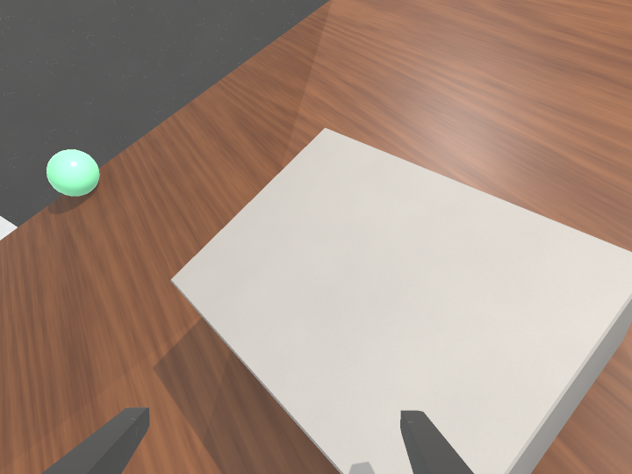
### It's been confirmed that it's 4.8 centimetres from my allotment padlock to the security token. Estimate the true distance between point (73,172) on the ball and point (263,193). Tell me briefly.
roughly 25.1 centimetres

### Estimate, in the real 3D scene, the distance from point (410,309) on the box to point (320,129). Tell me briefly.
Straight line: 21.6 centimetres.

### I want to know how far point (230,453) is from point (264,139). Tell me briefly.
I get 23.6 centimetres.

